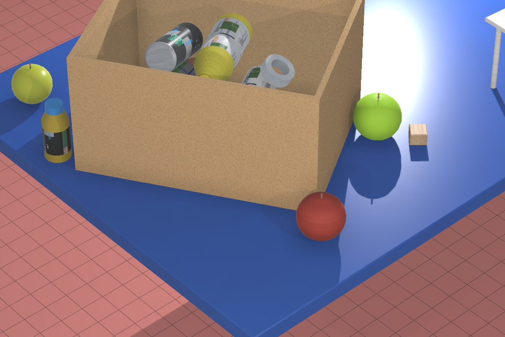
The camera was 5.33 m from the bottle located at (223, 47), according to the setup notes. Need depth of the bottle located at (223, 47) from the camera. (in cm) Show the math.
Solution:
Depth ≈ 533.0 cm (given)
No estimate is needed, so the answer is 533.0 cm.
